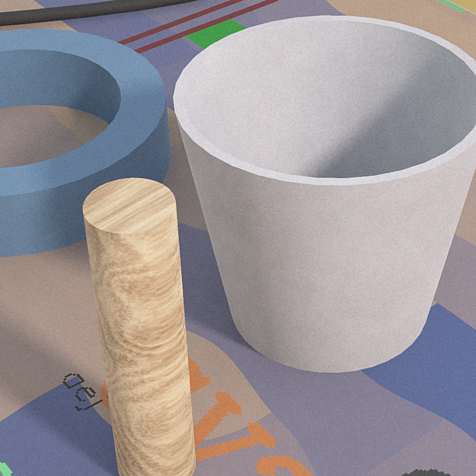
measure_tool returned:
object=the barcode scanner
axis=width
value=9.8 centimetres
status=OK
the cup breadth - 7.7 centimetres
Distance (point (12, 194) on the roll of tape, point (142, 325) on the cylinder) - 11.7 centimetres
